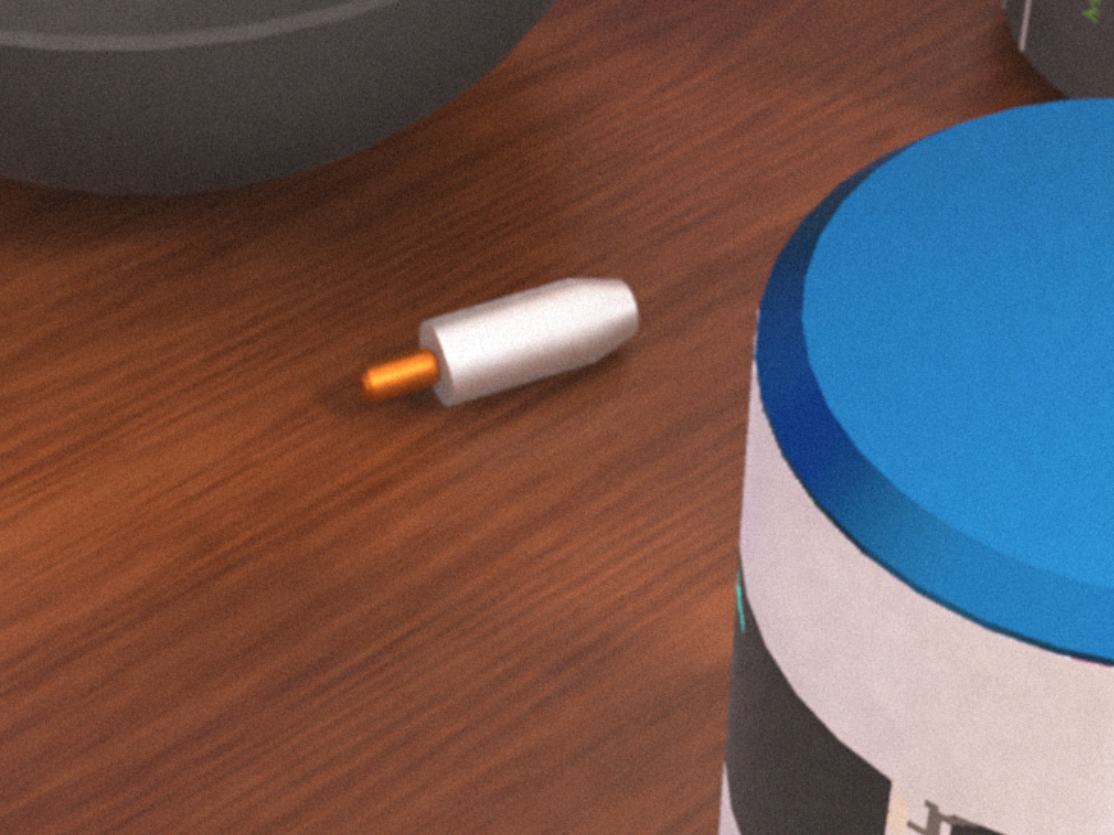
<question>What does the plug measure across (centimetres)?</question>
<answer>Approximately 1.2 centimeters.</answer>
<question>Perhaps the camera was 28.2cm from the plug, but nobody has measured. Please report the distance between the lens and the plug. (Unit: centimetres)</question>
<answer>Approximately 41.1 centimeters.</answer>
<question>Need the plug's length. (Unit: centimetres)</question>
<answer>Approximately 4 centimeters.</answer>
